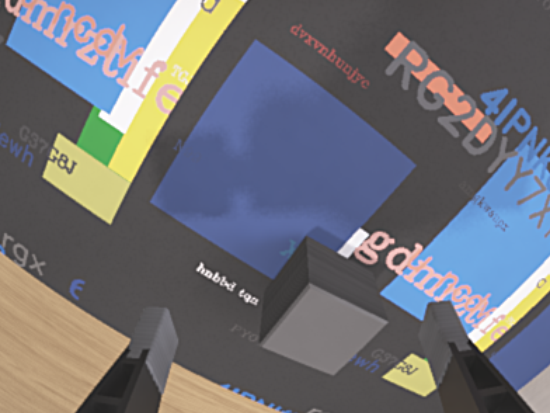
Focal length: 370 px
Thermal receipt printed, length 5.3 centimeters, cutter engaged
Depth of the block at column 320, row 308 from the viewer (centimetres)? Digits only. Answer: 15.7
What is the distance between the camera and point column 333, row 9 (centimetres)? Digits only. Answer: 14.7
